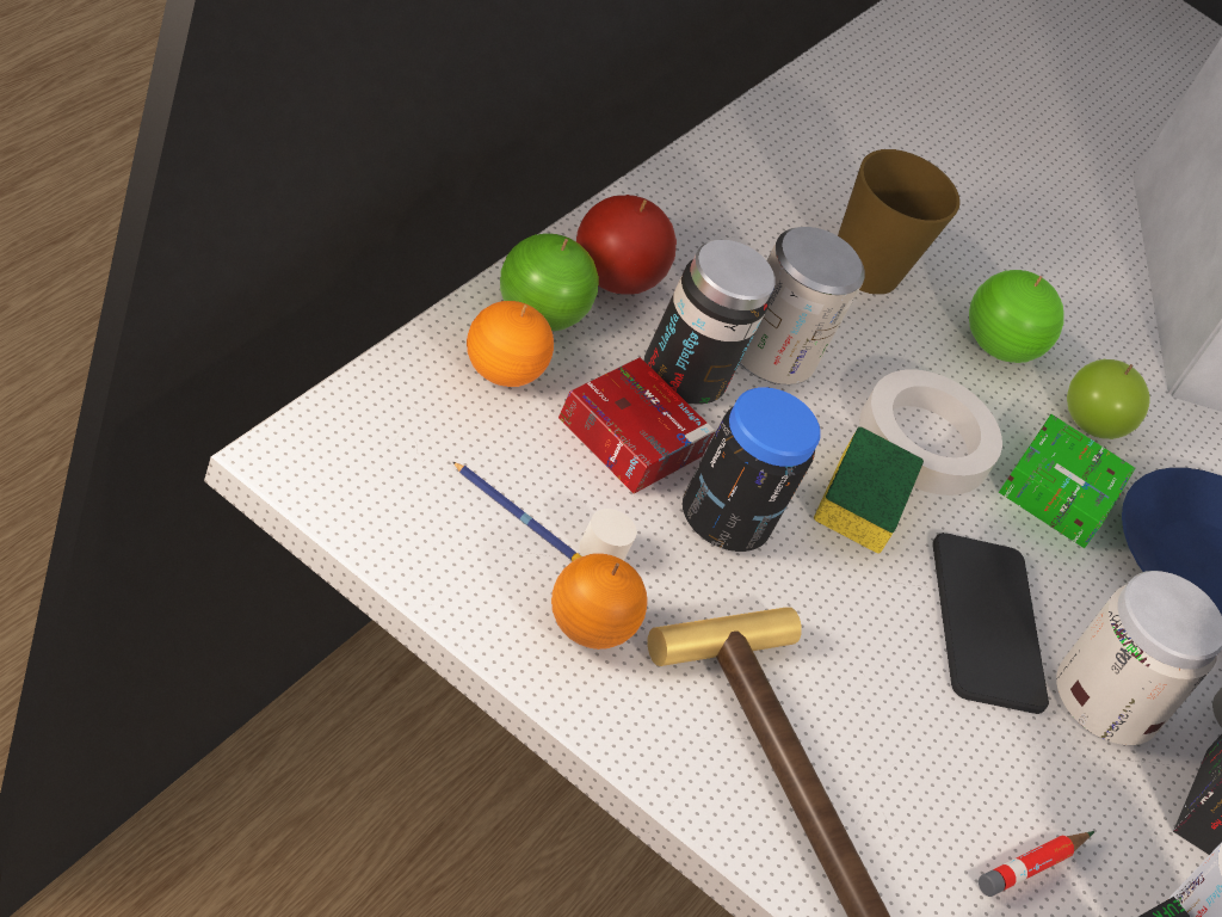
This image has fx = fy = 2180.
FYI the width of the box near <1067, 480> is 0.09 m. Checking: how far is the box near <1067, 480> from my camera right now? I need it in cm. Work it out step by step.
True span = 9.0 cm, as given
Edges: (1025, 453), (1110, 508)
Span in pixels = sqrt((1110 - 1025)^2 + (508 - 453)^2) = 101 px
Depth = focal length * true span / span in pixels = 2180 * 9.0 / 101 = 194.3 cm
